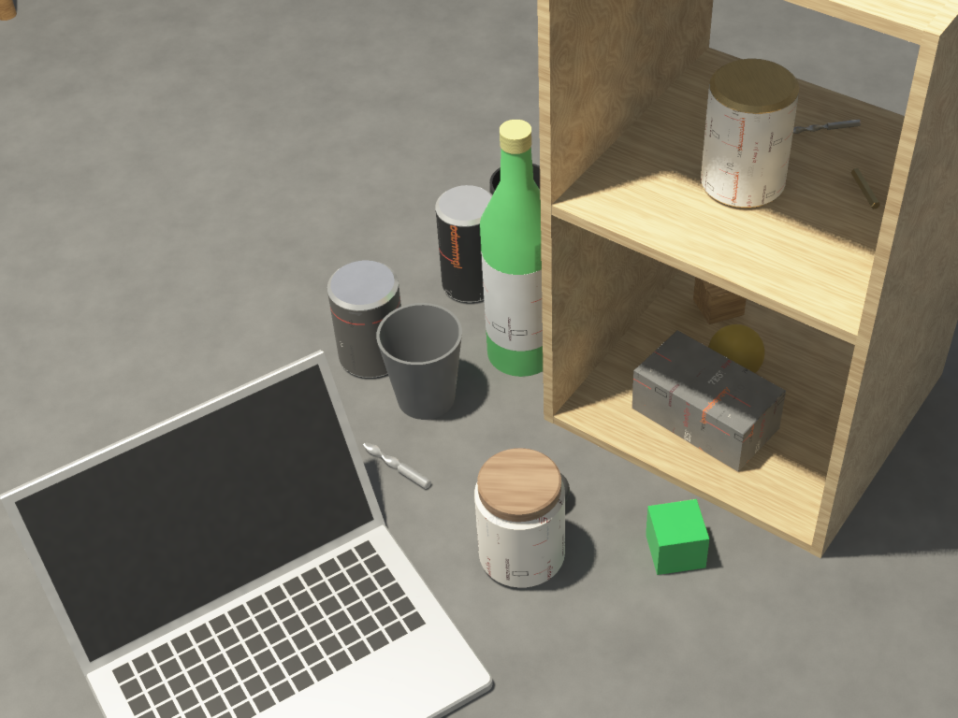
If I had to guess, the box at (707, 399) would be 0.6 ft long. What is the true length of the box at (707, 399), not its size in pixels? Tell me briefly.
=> 0.5 ft or so.
